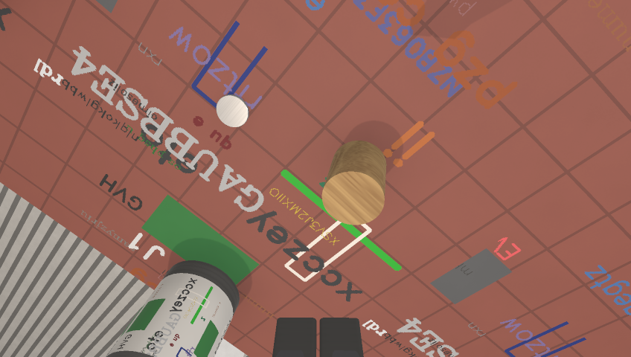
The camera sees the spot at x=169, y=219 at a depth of 30 cm.
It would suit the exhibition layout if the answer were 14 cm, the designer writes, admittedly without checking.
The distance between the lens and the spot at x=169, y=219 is 30 cm.
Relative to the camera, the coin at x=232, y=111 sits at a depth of 24 cm.
